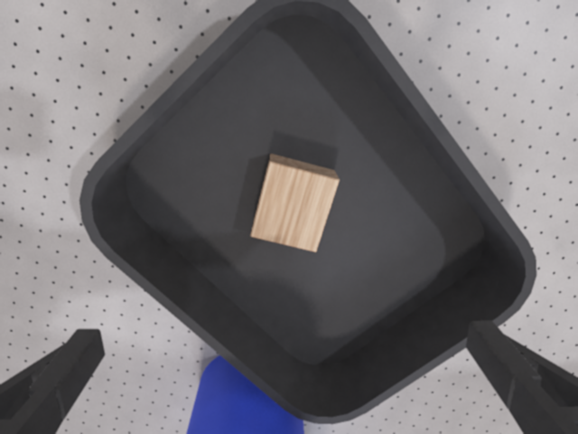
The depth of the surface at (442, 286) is 24.7 cm.
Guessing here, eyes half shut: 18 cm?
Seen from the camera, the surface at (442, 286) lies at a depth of 24.7 cm.
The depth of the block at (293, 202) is 20.5 cm.
